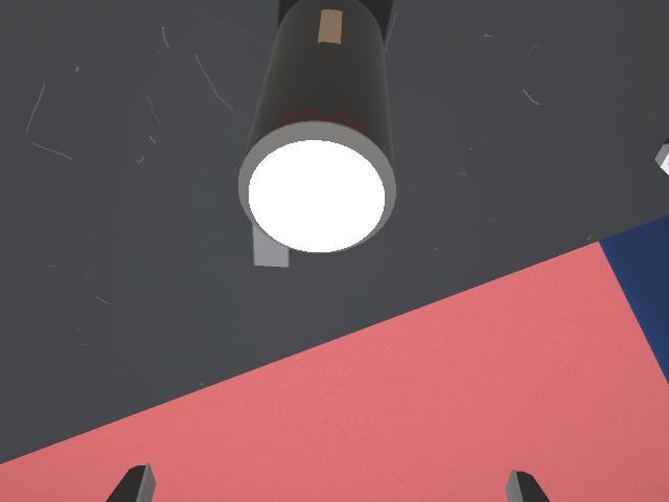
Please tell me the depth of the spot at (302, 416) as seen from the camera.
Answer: Depth: 168.2 cm.
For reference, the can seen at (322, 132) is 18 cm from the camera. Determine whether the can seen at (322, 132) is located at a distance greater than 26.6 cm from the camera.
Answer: No
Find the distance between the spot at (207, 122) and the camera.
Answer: 32.5 cm from the camera.
